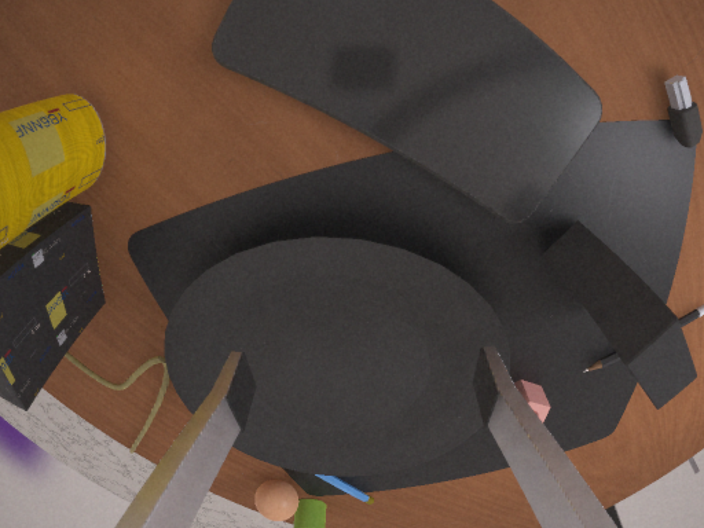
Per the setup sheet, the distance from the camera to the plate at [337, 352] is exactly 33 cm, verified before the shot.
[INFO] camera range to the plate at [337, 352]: 33 cm
